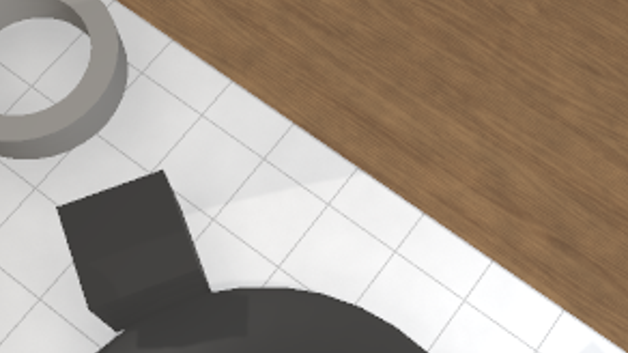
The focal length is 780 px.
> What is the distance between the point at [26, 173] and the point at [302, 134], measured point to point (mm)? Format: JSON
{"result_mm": 154}
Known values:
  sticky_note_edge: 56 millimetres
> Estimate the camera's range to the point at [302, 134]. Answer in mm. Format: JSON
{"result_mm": 444}
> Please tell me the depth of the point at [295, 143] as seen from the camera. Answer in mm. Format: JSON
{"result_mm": 442}
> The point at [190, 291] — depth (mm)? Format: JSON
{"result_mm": 385}
